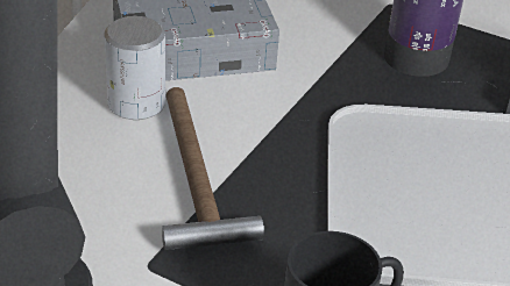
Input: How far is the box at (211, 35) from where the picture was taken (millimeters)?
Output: Approximately 1332 millimeters.
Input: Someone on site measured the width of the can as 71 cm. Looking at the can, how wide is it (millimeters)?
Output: About 71 millimeters, going by the photo. Is 71 cm a typo?
